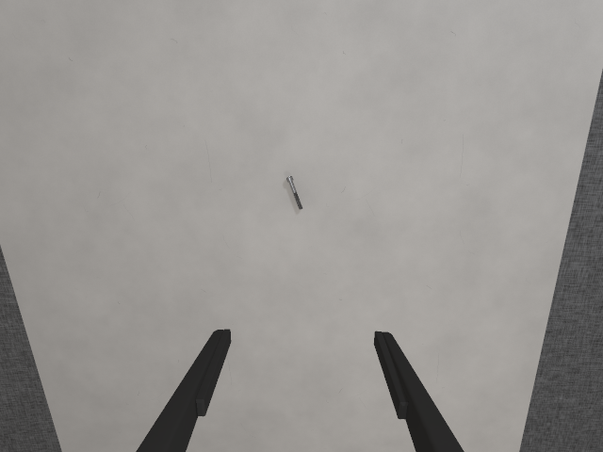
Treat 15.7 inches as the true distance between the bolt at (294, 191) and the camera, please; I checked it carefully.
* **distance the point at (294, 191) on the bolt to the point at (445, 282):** 9.2 inches
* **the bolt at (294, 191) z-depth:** 15.7 inches
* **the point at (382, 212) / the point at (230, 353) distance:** 11.4 inches
